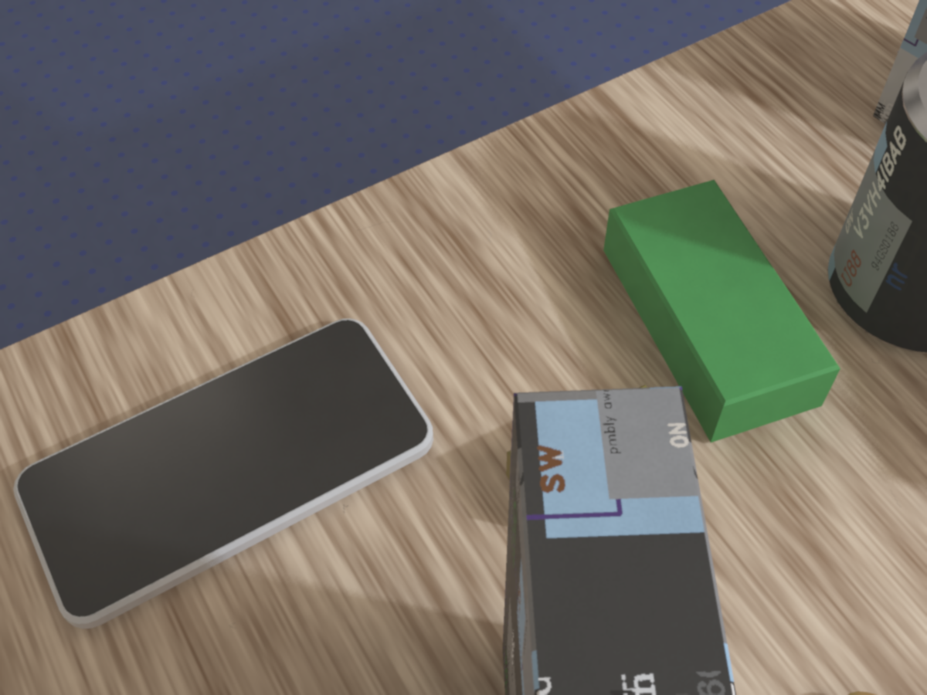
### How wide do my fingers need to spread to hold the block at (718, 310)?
~5.6 centimetres.

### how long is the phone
~15.2 centimetres.

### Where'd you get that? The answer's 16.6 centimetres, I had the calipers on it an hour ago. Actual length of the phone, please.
16.6 centimetres.

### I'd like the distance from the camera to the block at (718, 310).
~46.4 centimetres.

